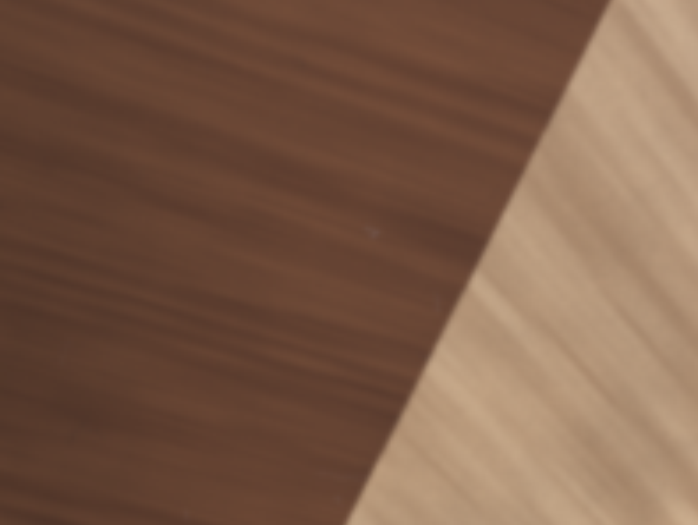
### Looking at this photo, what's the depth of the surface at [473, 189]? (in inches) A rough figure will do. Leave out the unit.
9

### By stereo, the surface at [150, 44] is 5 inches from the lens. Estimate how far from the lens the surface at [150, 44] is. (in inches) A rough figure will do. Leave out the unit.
5

